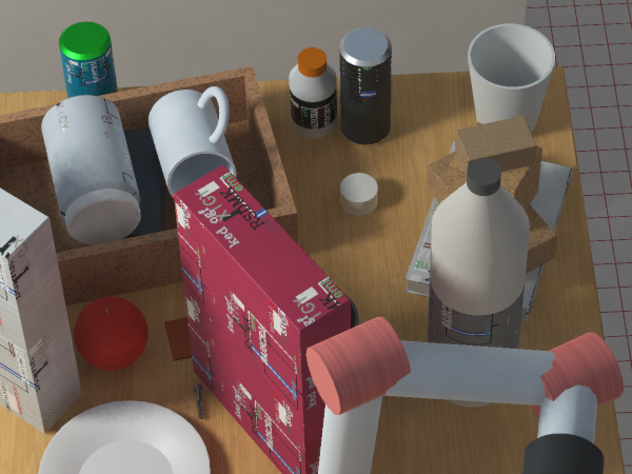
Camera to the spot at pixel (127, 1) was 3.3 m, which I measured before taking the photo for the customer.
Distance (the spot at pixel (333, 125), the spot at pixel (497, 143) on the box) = 0.32 m
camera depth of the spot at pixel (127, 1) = 3.3 m
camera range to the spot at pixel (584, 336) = 2.07 m
